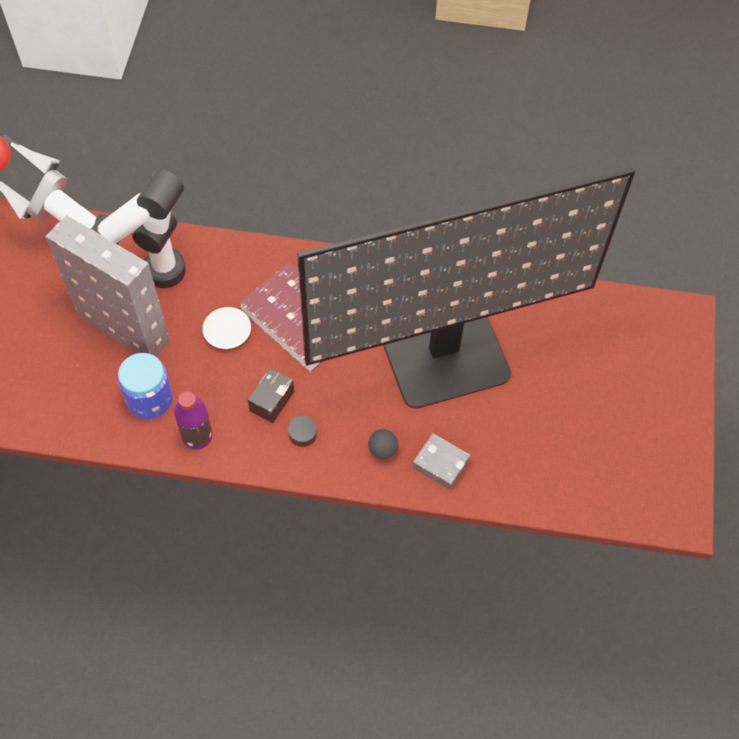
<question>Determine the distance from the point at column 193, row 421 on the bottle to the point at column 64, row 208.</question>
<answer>0.49 m.</answer>
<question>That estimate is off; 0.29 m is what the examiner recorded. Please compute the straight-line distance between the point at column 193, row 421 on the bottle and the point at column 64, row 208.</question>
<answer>0.29 m.</answer>
